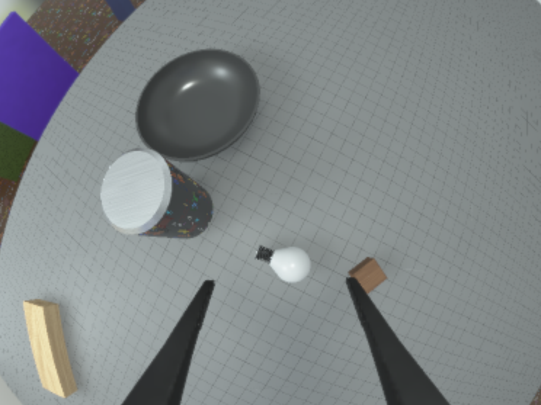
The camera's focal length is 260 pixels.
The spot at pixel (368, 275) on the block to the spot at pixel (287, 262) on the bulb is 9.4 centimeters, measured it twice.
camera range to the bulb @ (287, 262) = 25.8 centimeters
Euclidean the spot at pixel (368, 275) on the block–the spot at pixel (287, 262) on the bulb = 9.4 centimeters
